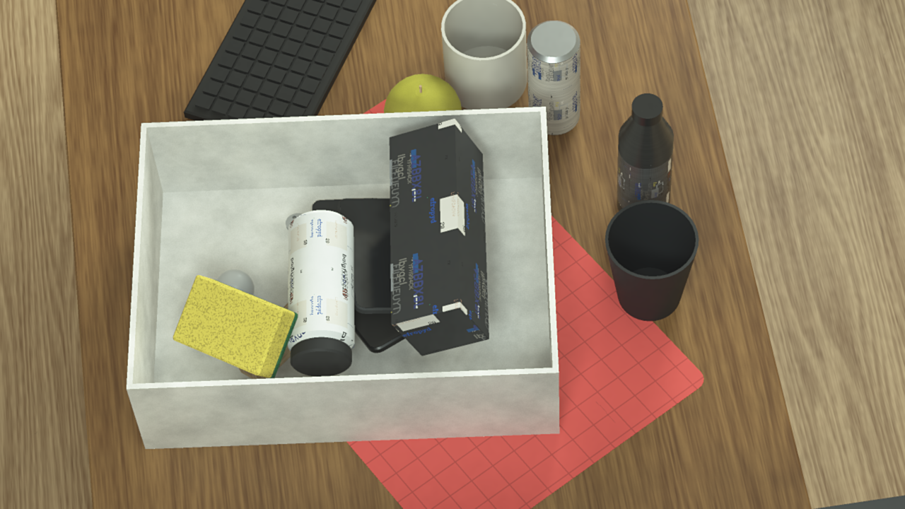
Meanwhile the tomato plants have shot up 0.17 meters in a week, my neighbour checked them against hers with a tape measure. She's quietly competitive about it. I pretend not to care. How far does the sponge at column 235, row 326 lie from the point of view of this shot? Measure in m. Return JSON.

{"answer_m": 2.34}

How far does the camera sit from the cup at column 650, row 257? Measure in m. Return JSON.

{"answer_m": 2.47}

